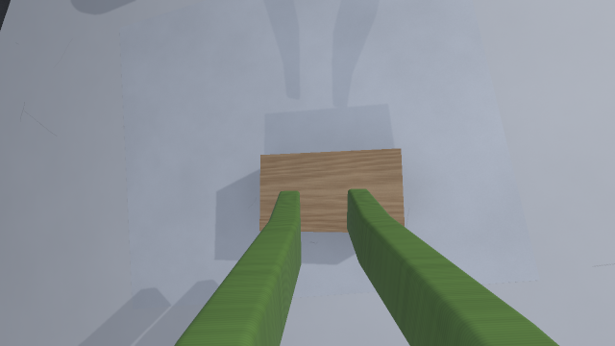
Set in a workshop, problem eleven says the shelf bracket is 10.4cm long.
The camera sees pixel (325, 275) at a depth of 19.2cm.
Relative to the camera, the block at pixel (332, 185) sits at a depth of 16.8cm.
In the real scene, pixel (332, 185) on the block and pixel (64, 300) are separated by 26.5cm, point to point.
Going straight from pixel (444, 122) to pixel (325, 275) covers 13.7cm.
